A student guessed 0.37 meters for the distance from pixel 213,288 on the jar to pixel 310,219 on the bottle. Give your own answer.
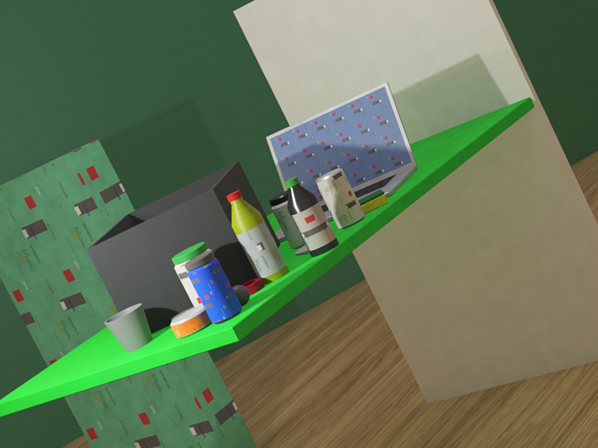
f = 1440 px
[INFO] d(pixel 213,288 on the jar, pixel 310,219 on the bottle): 0.31 meters
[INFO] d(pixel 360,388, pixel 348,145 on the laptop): 1.5 meters
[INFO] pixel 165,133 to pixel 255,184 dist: 0.47 meters
